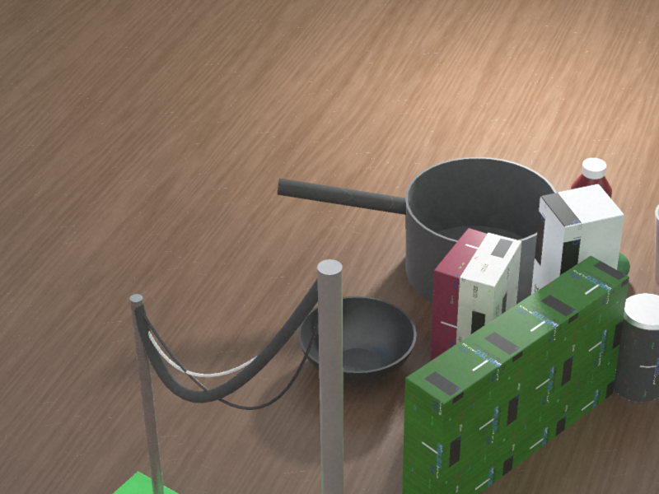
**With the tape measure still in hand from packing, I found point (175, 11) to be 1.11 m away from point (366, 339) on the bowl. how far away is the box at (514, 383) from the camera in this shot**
1.87 m

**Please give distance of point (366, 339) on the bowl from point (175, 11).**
1.11 m

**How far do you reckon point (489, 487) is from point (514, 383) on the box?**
0.17 m

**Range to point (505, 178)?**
2.34 m

